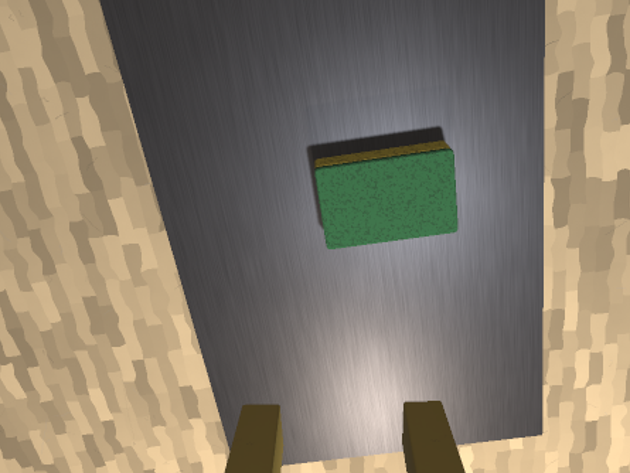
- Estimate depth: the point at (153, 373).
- 51.4 cm.
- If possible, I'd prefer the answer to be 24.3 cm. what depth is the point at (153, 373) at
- 51.4 cm.
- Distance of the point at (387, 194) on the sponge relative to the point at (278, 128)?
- 9.8 cm.
